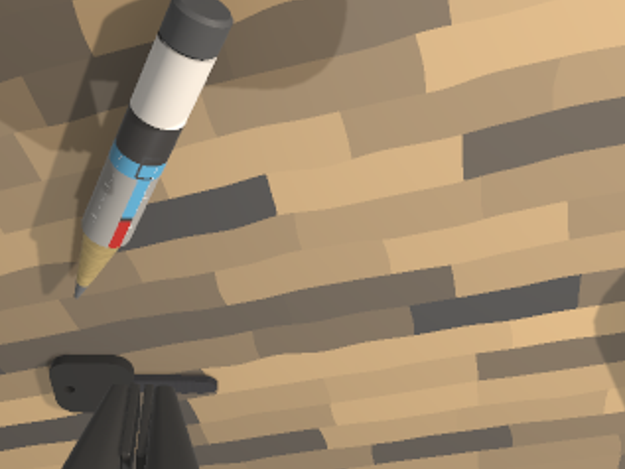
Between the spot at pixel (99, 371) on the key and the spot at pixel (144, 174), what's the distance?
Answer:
Approx. 9.2 cm.
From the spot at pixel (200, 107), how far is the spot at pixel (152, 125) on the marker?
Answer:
Approx. 1.7 cm.
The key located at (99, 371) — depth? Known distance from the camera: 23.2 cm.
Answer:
23.2 cm.
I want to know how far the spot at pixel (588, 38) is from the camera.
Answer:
Approx. 16.8 cm.
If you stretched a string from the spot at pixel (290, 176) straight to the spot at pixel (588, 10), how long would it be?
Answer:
Approx. 7.9 cm.
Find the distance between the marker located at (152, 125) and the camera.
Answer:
Approx. 15.6 cm.
